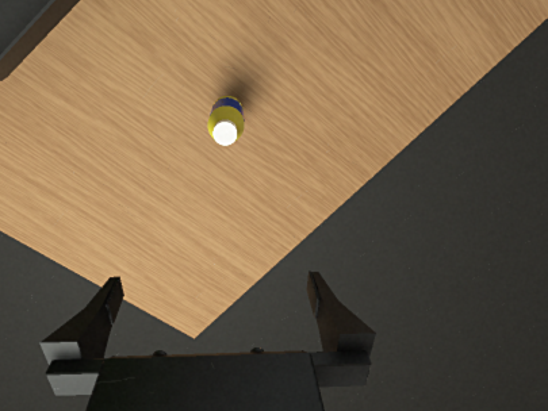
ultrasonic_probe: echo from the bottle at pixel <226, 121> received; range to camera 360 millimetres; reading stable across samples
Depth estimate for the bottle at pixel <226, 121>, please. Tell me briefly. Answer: 360 millimetres.
